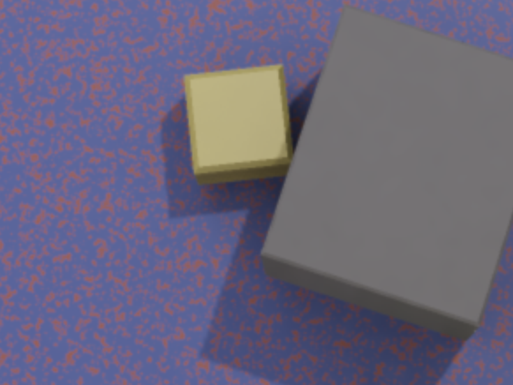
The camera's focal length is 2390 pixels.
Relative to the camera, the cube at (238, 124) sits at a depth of 56.6 cm.
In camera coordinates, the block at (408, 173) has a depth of 53.5 cm.
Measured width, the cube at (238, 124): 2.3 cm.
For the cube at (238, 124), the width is 2.3 cm.
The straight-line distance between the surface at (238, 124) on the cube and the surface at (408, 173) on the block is 5 cm.
